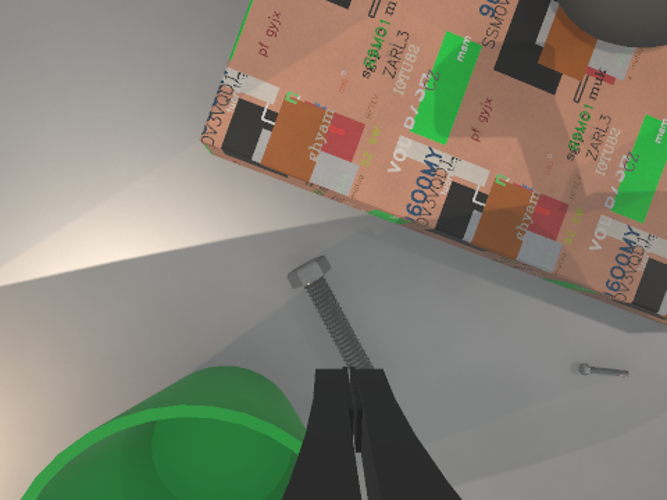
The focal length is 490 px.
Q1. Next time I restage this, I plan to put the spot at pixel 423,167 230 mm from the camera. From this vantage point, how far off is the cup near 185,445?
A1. ~199 mm

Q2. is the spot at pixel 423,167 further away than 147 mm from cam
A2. yep

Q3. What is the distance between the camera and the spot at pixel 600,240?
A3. ~185 mm

